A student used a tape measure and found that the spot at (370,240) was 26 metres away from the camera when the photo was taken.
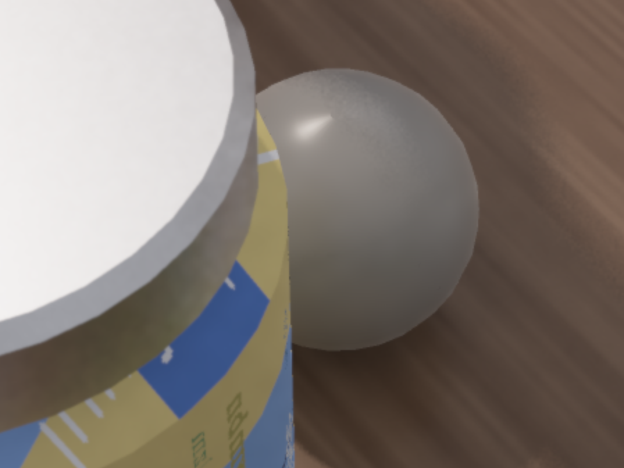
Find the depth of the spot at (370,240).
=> I think there's been a mix-up: it looks like 0.288 metres, not 26 metres.
